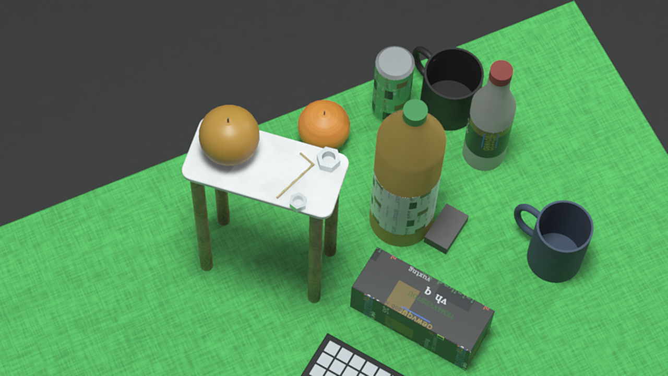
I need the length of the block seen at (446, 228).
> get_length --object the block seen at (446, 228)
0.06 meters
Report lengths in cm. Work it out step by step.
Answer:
Physical size ≈ 6.0 cm (from the question)
So the length is 6.0 cm.
